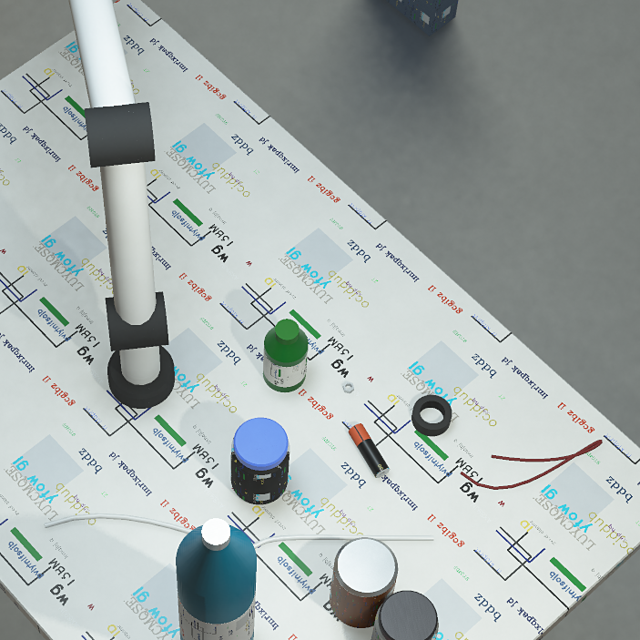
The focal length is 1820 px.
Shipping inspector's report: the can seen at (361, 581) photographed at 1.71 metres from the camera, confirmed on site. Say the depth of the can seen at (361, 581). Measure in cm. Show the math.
Depth ≈ 171.0 cm (given)
Answer: 171.0 cm
